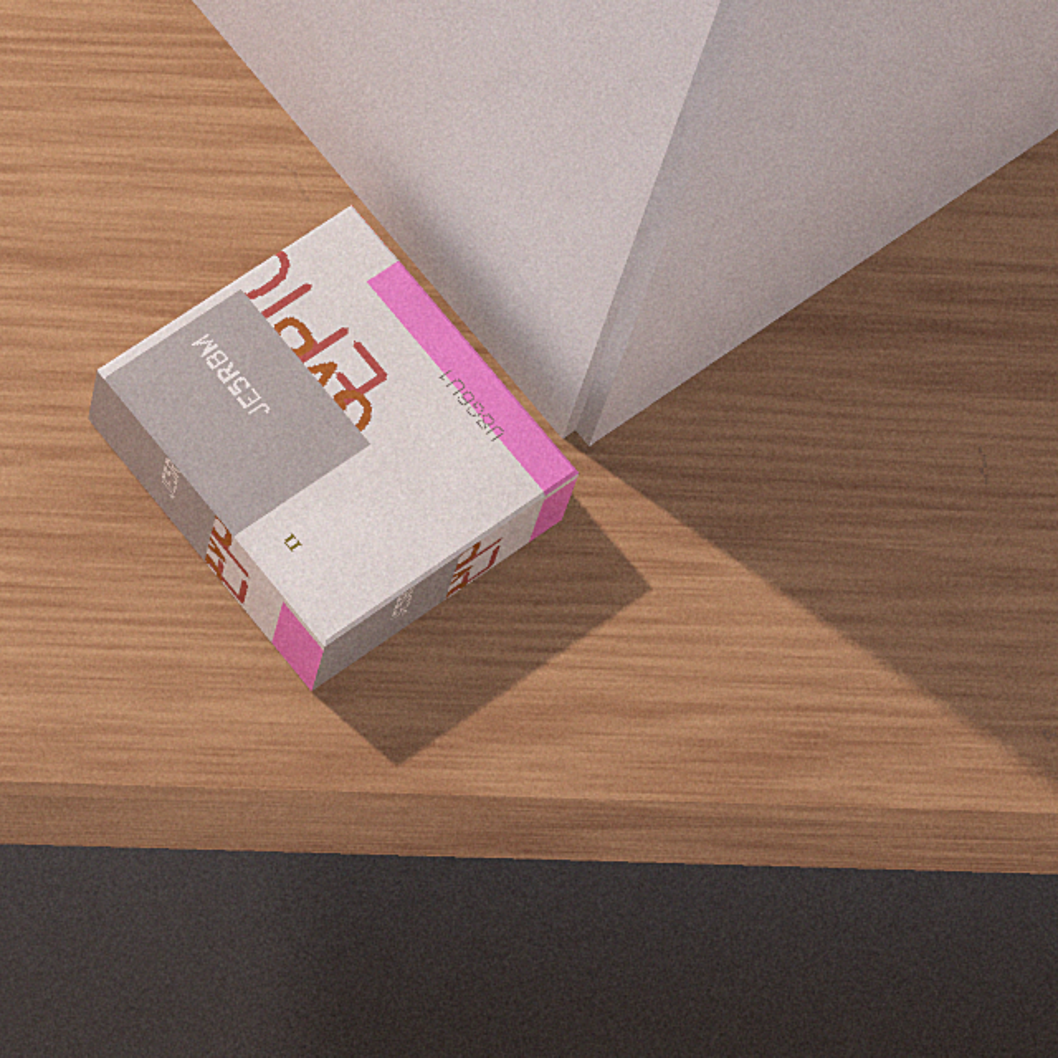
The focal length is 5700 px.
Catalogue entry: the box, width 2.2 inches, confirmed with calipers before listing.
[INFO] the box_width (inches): 2.2
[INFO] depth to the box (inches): 36.2
